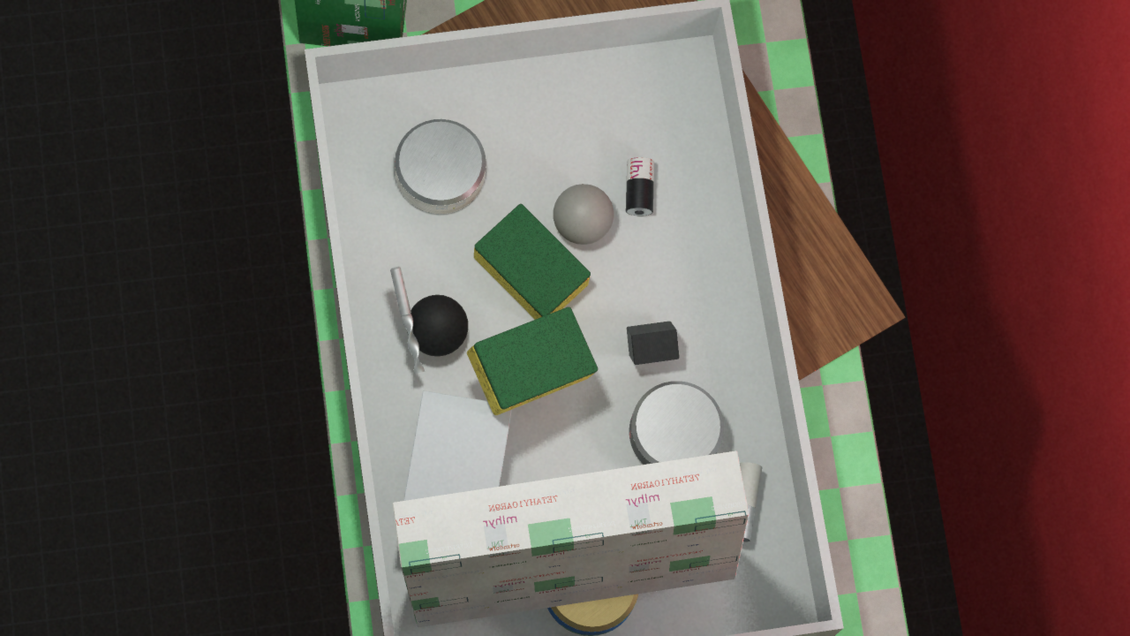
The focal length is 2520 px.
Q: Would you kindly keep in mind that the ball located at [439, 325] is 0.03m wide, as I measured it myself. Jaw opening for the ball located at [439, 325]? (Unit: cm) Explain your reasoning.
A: Real span = 3.0 cm (as stated)
So the width is 3.0 cm.
